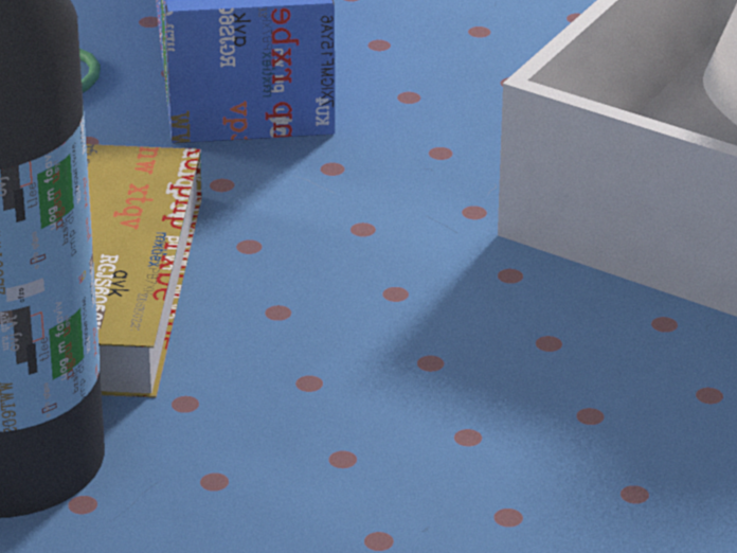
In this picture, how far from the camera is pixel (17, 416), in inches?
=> 39.2 inches
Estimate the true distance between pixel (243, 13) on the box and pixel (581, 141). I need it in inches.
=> 6.7 inches
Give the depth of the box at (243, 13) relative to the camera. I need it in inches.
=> 47.2 inches
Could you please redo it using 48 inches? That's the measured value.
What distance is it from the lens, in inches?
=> 48 inches
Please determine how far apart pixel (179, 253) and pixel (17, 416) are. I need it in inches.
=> 6.8 inches
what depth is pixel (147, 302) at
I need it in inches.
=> 43.6 inches
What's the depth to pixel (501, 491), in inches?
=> 41.3 inches
